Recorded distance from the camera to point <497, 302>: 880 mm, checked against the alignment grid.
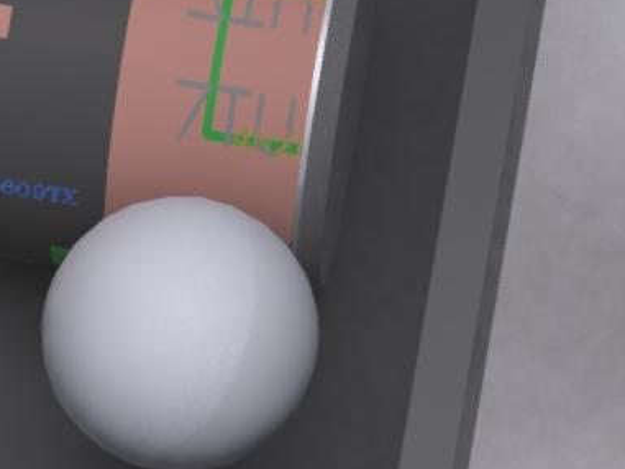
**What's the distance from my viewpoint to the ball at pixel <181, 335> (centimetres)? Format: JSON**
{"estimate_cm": 78.5}

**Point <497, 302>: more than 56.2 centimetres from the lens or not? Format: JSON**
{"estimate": true}

